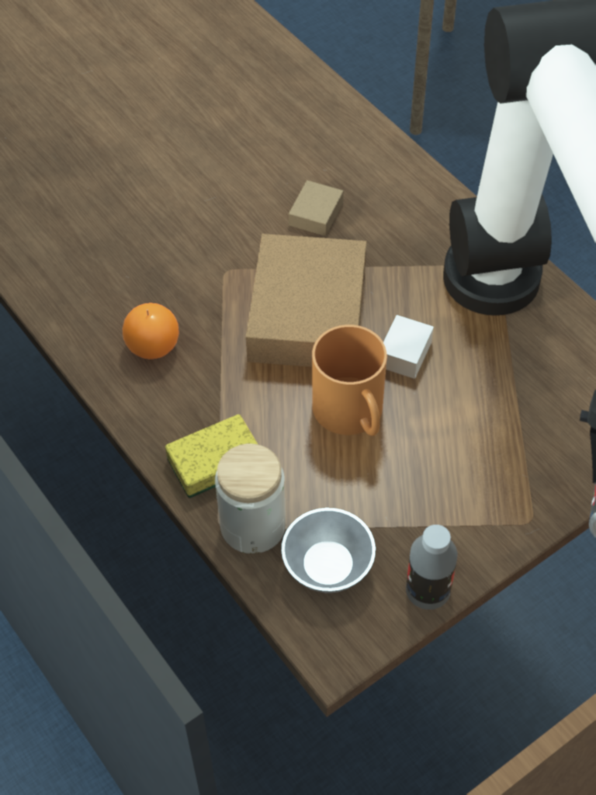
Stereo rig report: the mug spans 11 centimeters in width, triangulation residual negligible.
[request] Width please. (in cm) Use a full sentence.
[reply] The true width of the mug is 11 centimeters.
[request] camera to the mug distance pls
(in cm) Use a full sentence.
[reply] The camera sees the mug at a depth of 207 centimeters.
